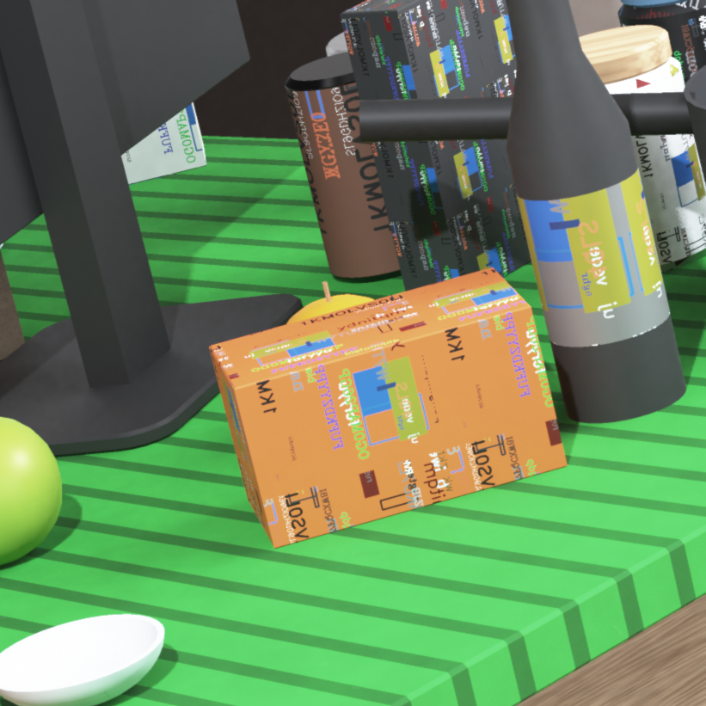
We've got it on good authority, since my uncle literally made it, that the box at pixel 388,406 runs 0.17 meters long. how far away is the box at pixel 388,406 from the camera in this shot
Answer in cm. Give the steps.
Real span ≈ 17.0 cm (given)
Edges: (234, 449), (543, 363)
Apparent span = √((543 − 234)² + (449 − 363)²) = 321 px
Focal length ≈ 3970 px
Distance from the camera = focal length × real span / apparent span = 3970 × 17.0 / 321 = 210.2 cm
